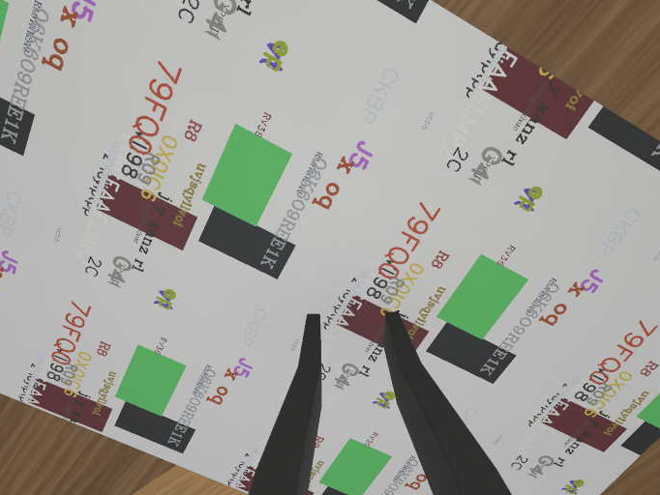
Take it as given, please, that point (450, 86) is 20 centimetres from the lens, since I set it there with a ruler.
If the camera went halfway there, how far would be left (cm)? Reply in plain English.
That comes to 10 centimetres.
